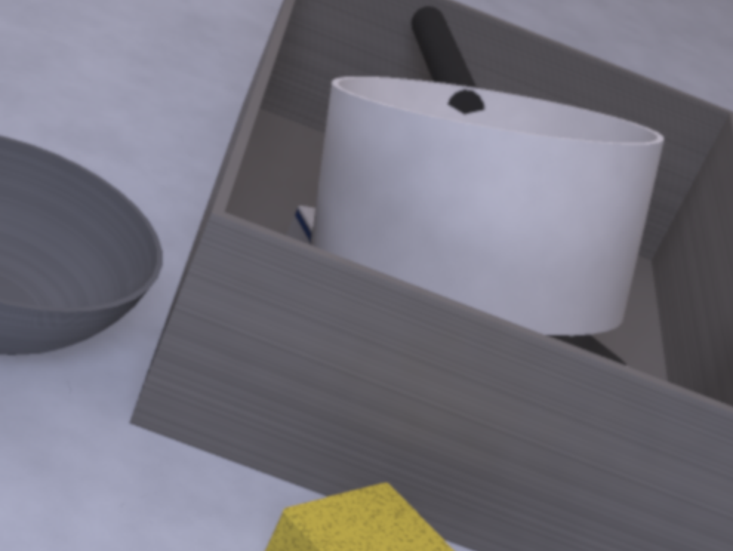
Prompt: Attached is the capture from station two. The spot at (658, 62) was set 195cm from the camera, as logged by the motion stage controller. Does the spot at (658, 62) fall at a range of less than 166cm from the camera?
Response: no

